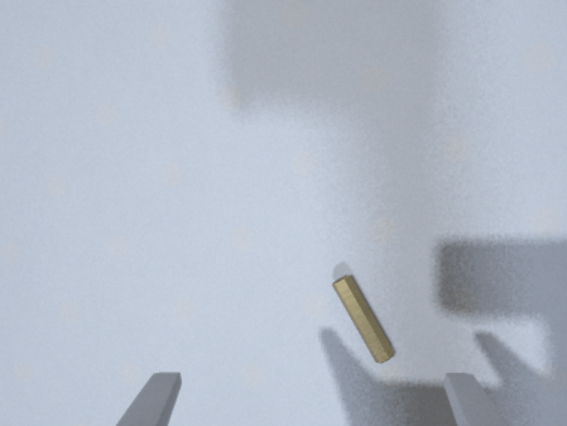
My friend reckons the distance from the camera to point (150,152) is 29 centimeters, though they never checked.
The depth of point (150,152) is 22 centimeters.
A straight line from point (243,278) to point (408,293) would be 8 centimeters long.
